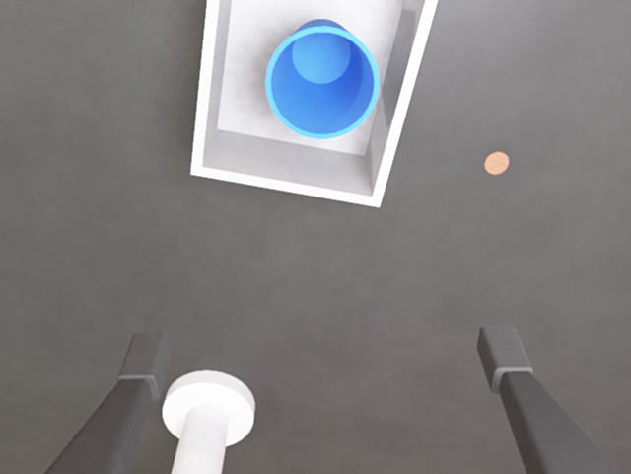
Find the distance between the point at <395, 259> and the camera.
roughly 0.512 m
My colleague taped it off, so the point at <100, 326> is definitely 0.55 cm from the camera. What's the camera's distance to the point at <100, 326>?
Roughly 0.549 m. The 0.55 cm figure must have the wrong number or unit.
